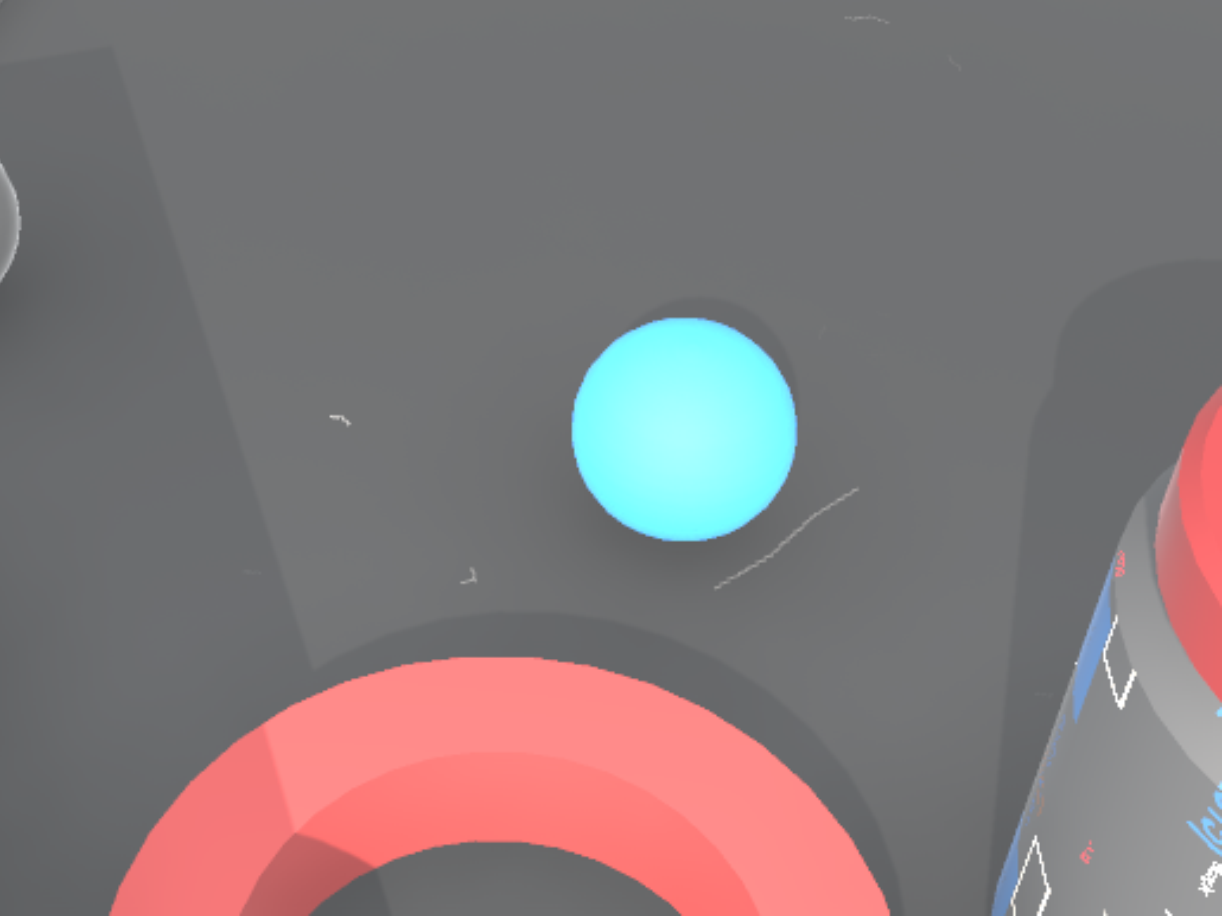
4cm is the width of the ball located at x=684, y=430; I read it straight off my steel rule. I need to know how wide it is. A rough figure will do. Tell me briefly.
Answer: 4cm wide.
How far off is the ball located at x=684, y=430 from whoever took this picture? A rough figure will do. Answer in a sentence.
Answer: It's 34cm away.
